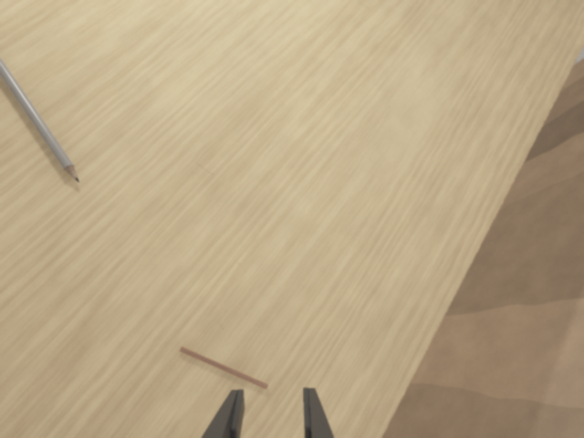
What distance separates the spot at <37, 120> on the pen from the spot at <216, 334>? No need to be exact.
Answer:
21 cm
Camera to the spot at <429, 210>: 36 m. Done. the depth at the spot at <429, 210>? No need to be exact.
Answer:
36 m can't be right. It looks like about 36 cm.
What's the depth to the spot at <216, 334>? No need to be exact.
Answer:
28 cm
